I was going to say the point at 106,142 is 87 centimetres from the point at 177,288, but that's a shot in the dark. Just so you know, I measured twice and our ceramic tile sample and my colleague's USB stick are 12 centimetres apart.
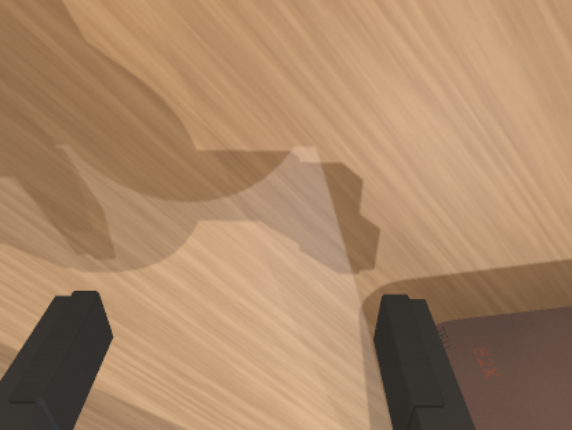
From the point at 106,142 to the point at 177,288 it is 4.8 centimetres.
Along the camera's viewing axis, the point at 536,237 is 11.4 centimetres out.
